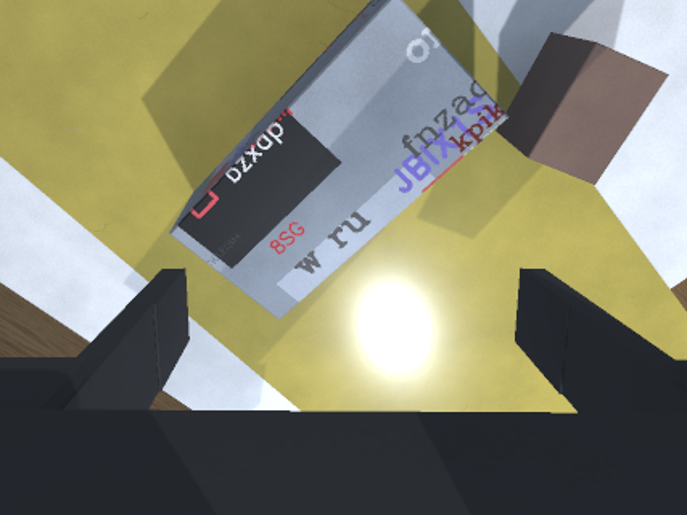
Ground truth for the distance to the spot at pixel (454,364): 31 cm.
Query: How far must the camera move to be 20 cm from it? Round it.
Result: That comes to 11 cm.
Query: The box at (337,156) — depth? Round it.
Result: The camera is 20 cm from the box at (337,156).
